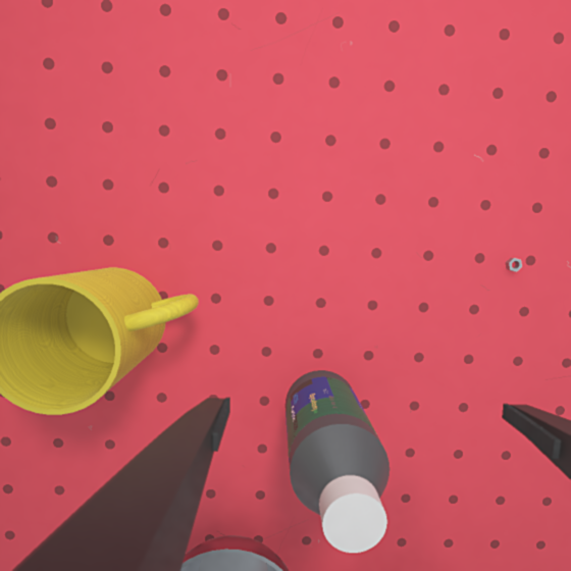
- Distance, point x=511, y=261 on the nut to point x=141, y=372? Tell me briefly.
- Estimated: 30.1 centimetres.
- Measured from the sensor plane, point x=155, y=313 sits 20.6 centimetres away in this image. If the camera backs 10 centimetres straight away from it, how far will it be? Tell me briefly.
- That would be 30.6 centimetres.
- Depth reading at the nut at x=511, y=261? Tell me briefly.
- It's 27.7 centimetres away.
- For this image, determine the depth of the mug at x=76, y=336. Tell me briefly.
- Depth: 27.4 centimetres.
